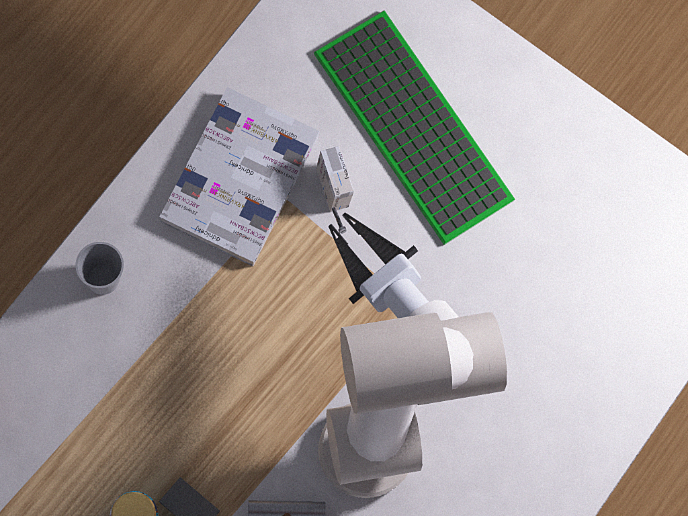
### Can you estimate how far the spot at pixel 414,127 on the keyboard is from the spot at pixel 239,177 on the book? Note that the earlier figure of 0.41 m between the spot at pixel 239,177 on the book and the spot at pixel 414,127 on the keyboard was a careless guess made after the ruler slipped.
0.28 m

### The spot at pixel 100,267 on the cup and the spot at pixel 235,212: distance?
0.21 m

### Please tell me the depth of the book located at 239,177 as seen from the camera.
2.51 m

